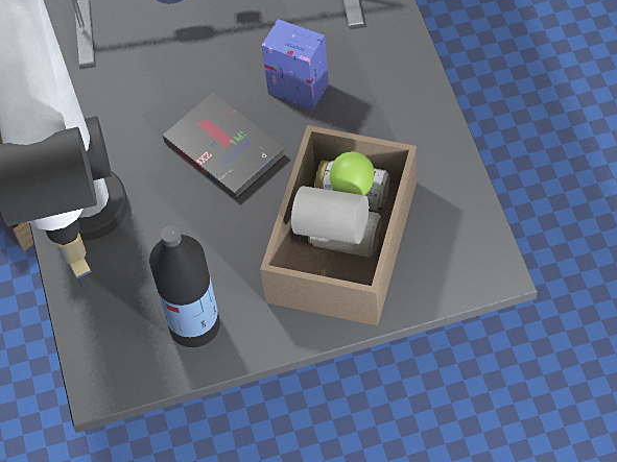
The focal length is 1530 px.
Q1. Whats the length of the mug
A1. I'd say 0.13 meters.

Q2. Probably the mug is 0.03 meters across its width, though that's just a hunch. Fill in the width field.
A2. Just about 0.08 meters.

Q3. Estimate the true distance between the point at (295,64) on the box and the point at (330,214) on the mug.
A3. Somewhere around 0.35 meters.

